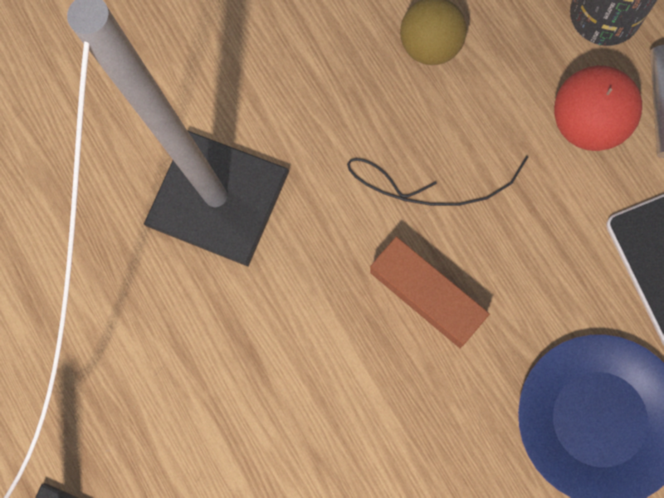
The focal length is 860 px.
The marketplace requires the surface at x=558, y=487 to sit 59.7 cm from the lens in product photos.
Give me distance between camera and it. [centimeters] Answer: 79
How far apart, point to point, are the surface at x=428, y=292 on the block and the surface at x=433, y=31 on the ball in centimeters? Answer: 25.3
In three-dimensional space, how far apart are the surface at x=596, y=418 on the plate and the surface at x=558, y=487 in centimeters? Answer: 7.5
